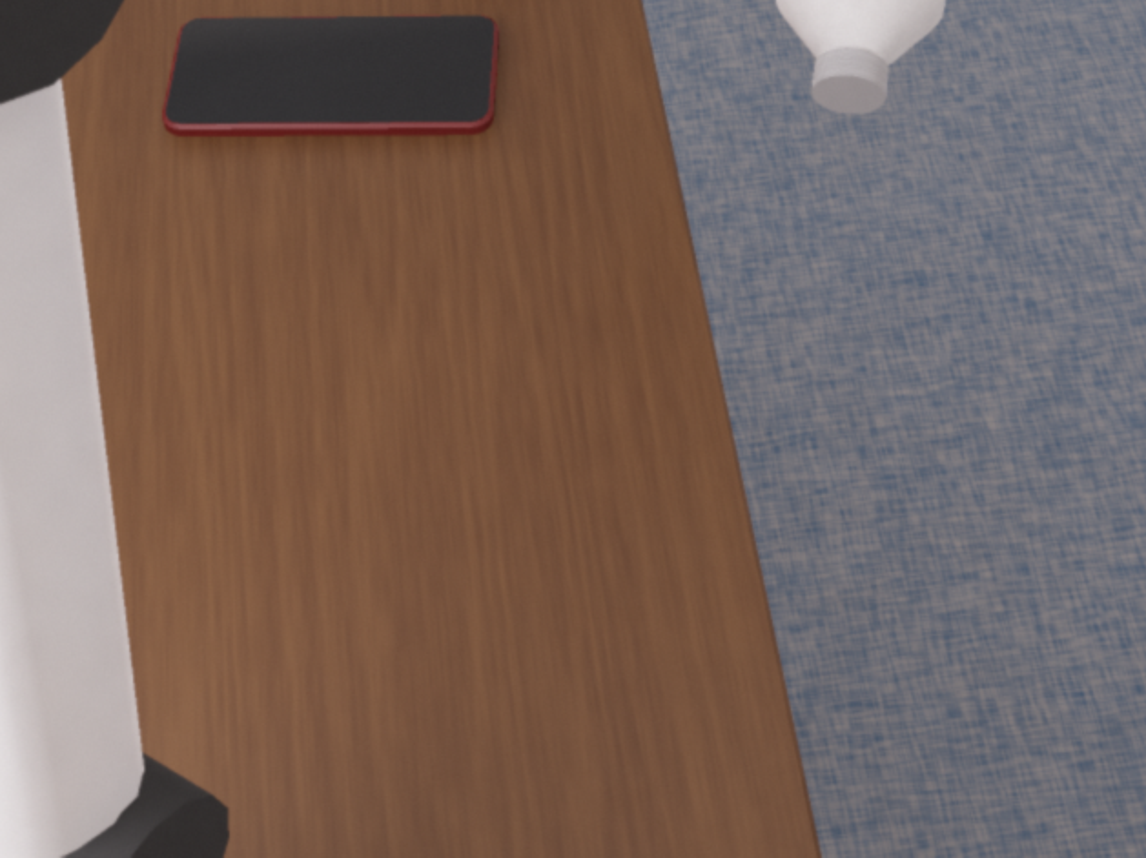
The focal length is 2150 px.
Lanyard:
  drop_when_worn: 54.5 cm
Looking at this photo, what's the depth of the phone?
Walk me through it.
True size ≈ 15.3 cm
Edges: (169, 77), (496, 74)
Size in pixels = √((496 - 169)² + (77 - 74)²) = 327 px
Depth = focal length × true size / size in pixels = 2150 × 15.3 / 327 = 100.6 cm
